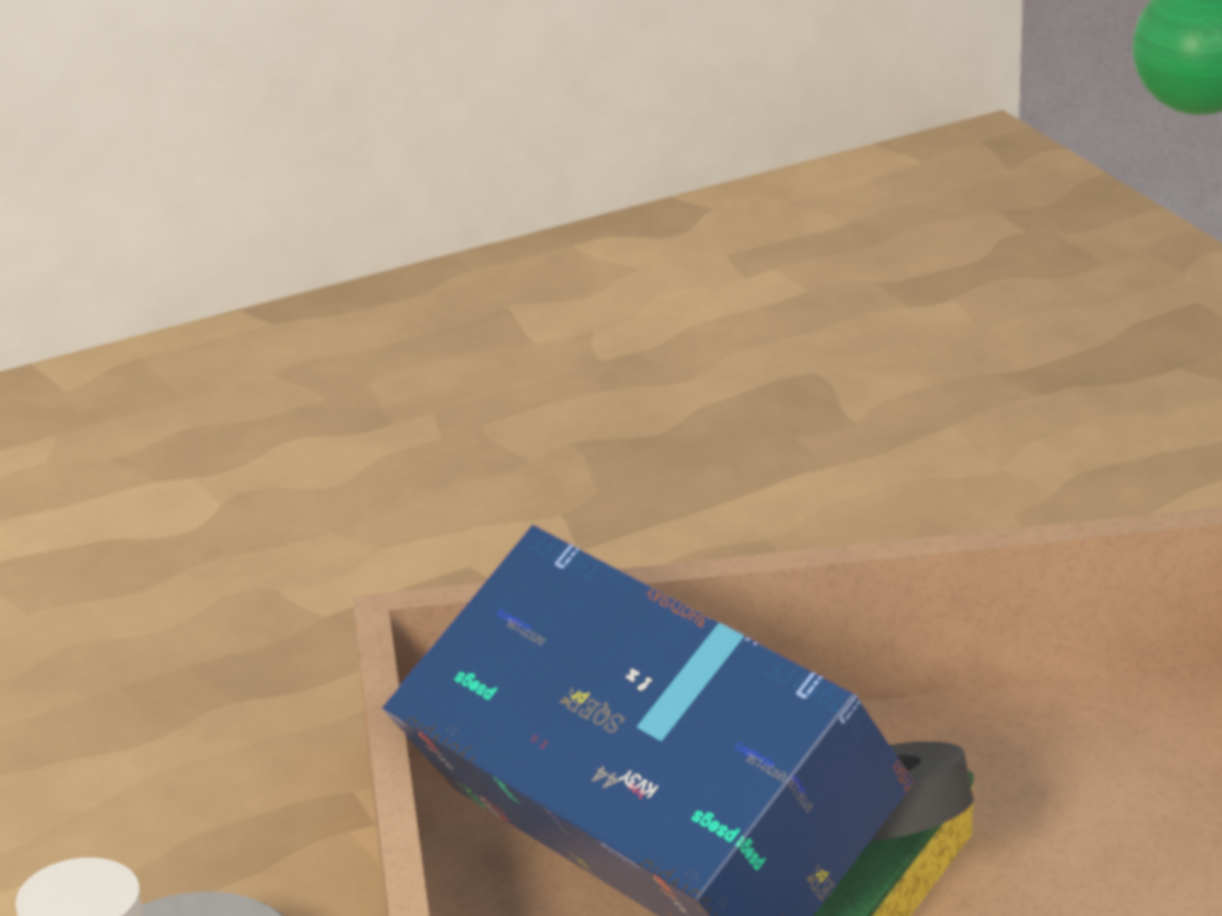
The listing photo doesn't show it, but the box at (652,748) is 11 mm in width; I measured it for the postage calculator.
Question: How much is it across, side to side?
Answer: That 11 mm doesn't fit this picture. I'd estimate 10.9 cm.

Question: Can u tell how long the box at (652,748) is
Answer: about 18.6 cm

